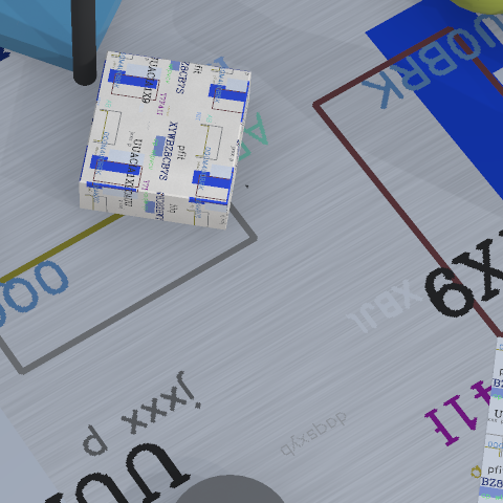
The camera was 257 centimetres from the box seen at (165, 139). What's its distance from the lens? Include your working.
Depth ≈ 257.0 cm, as given
No estimate is needed, so the answer is 257.0 cm.
